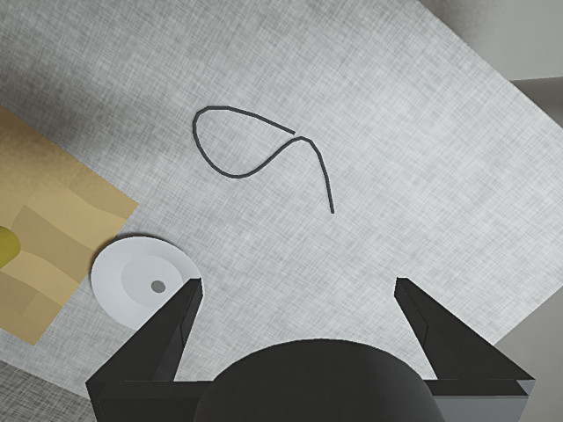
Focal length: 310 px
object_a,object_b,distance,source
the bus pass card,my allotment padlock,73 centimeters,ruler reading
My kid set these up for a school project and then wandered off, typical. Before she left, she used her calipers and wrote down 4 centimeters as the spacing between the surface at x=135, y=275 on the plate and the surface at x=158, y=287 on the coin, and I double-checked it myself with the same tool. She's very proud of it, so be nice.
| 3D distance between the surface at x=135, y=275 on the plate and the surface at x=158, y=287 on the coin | 4 centimeters |
